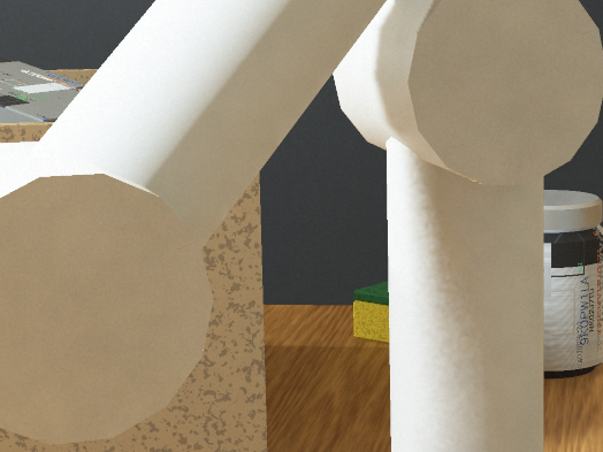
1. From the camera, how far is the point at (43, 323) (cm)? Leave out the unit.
45.7
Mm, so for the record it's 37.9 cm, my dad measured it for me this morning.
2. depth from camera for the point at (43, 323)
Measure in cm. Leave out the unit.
37.9
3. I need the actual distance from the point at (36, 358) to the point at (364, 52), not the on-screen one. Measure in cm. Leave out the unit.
16.8
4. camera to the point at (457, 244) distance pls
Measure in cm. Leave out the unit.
49.2
